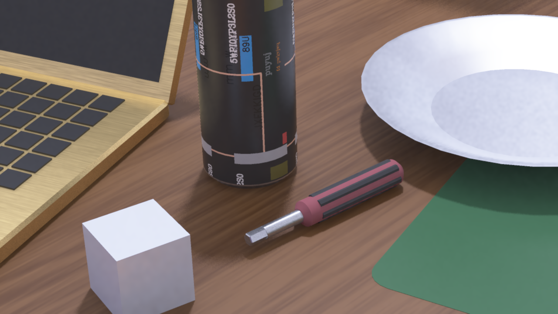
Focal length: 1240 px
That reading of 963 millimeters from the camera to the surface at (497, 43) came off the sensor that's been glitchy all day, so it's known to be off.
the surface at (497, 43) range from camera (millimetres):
800
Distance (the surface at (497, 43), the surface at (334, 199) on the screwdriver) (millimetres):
214
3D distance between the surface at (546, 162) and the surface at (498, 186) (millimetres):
31
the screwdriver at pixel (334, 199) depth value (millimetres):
645
